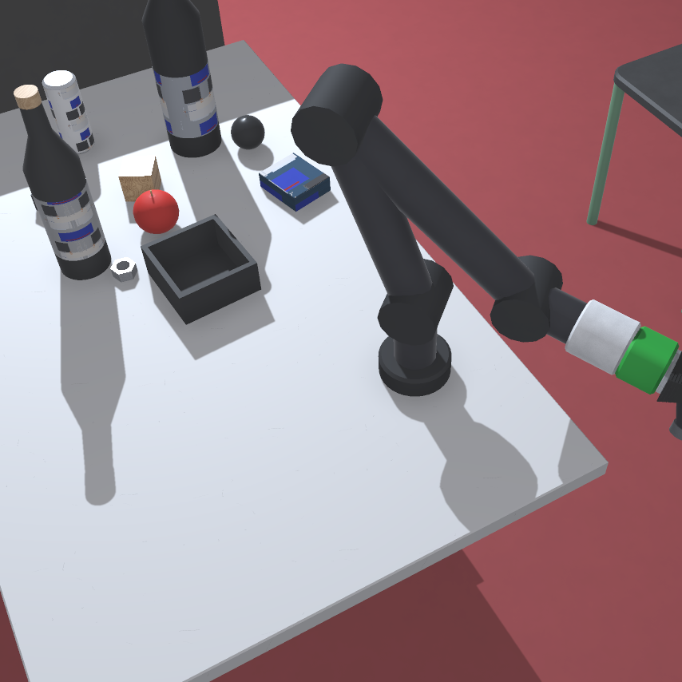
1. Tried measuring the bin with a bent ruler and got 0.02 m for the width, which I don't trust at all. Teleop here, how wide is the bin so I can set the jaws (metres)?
0.13 m
